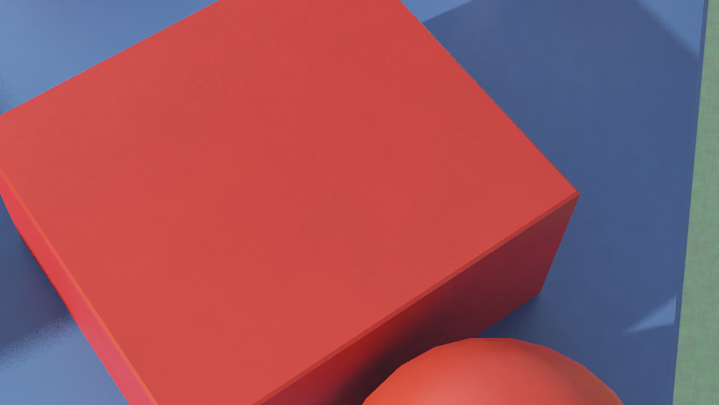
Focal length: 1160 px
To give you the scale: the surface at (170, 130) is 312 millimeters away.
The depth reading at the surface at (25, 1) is 411 millimeters.
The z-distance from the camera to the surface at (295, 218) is 300 millimeters.
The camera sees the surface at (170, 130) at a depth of 312 millimeters.
